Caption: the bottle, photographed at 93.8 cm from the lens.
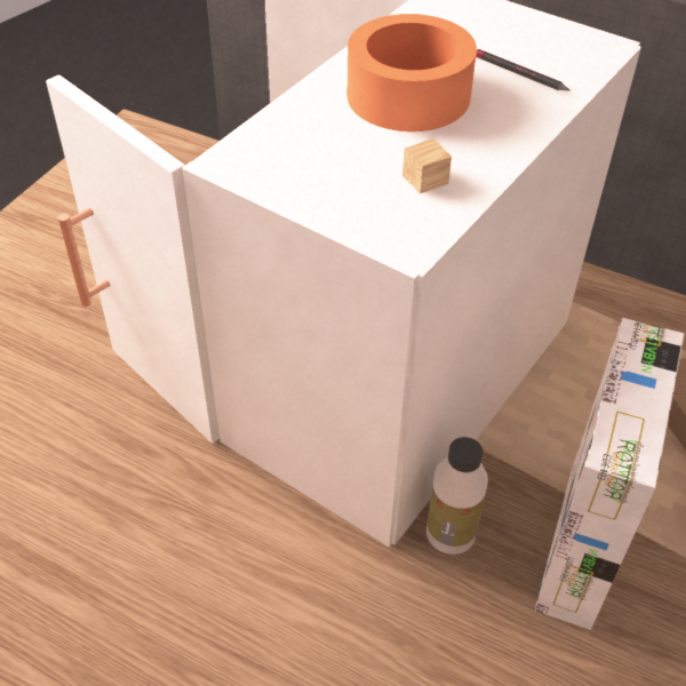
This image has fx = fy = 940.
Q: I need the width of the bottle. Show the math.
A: Depth ≈ 93.8 cm (given)
Opposite edges: (432, 491), (482, 499)
Size in pixels = √((482 − 432)² + (499 − 491)²) = 51 px
True size = depth × size in pixels / focal length = 93.8 × 51 / 940 = 5.1 cm
